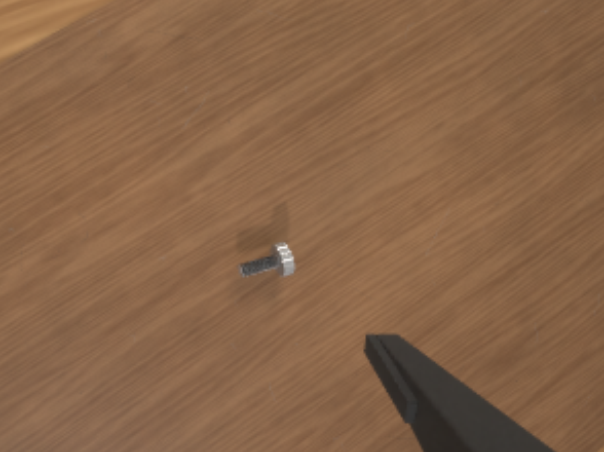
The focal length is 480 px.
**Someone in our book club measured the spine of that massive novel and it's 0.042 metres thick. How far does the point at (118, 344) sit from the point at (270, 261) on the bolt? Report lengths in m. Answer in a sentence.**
My estimate is 0.074 metres.

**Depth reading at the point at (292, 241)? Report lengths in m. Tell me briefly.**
About 0.23 metres.

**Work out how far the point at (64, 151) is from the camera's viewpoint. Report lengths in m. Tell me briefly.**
Somewhere near 0.177 metres.

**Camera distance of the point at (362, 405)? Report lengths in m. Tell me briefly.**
Around 0.263 metres.

